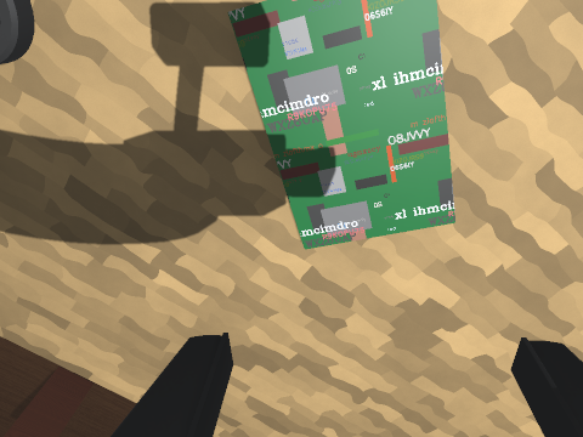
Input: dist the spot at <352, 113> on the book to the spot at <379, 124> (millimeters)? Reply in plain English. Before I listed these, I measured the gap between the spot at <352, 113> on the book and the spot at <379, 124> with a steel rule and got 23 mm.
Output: I'll go with the given 23 mm.
